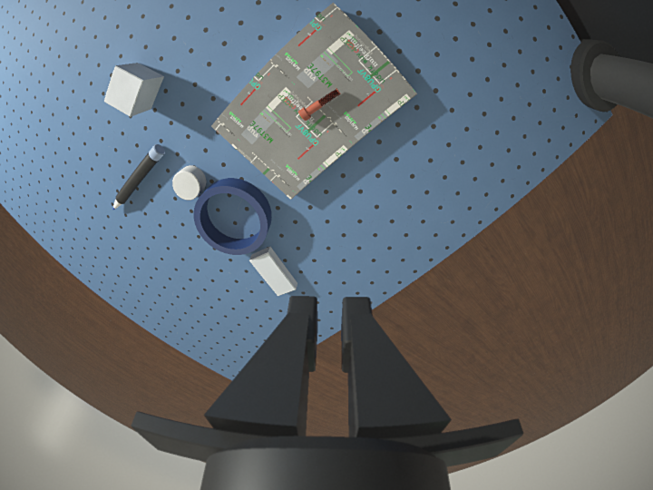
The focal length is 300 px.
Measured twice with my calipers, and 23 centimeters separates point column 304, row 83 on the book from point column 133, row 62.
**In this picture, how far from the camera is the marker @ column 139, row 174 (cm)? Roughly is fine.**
35 centimeters

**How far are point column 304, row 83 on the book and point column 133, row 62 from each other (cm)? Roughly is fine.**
23 centimeters

